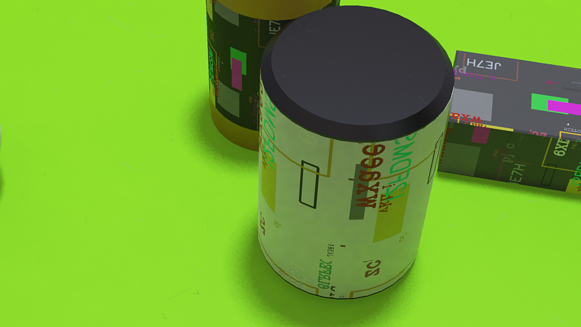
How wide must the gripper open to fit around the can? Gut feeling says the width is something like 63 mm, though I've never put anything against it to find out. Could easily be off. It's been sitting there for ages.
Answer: 71 mm.
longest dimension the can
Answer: 126 mm.
